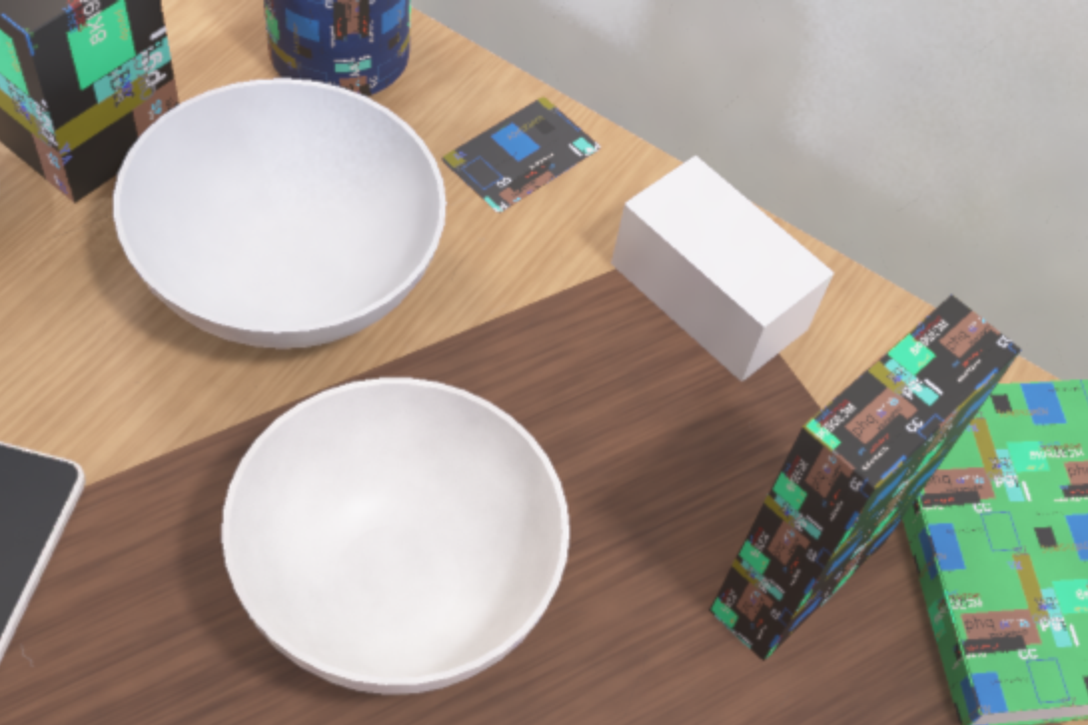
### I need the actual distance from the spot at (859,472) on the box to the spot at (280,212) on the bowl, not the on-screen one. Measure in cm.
Around 40.7 centimeters, point to point.

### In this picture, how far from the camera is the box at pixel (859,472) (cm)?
The box at pixel (859,472) sits about 53.6 centimeters away.

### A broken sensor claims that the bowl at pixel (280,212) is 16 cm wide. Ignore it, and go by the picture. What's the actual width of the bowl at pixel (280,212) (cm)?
Maybe 17.2 centimeters.

